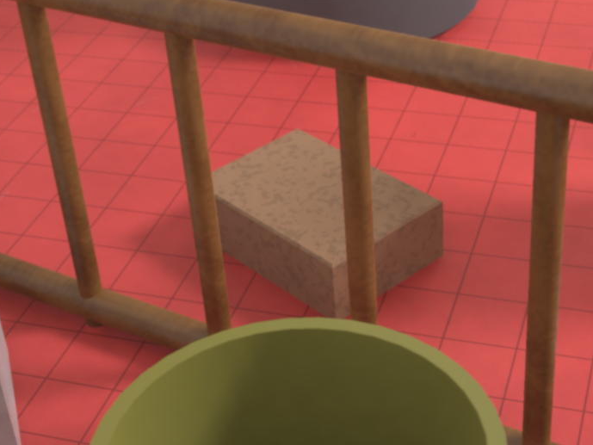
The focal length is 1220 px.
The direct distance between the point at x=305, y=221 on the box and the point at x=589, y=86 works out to 15.3 cm.
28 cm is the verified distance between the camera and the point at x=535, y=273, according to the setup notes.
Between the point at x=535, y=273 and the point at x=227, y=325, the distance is 10.8 cm.
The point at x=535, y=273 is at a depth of 28 cm.
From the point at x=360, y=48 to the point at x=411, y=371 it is 9.1 cm.
